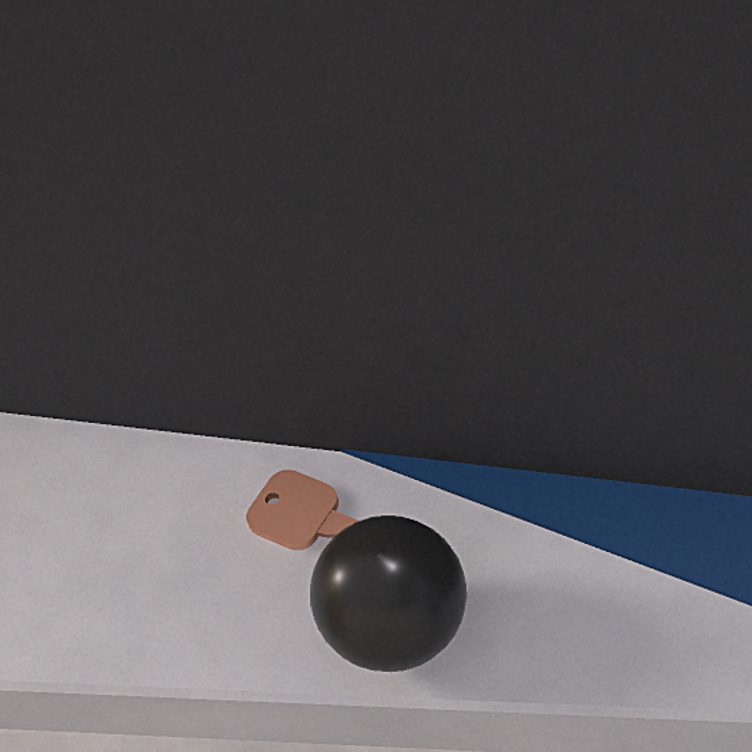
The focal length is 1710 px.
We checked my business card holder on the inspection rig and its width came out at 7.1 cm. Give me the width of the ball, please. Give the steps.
Distance ≈ 42.4 cm
Edges: (310, 593), (465, 593)
Span in pixels = 465 - 310 = 155 px
Physical span = distance * span in pixels / focal length = 42.4 * 155 / 1710 = 3.8 cm
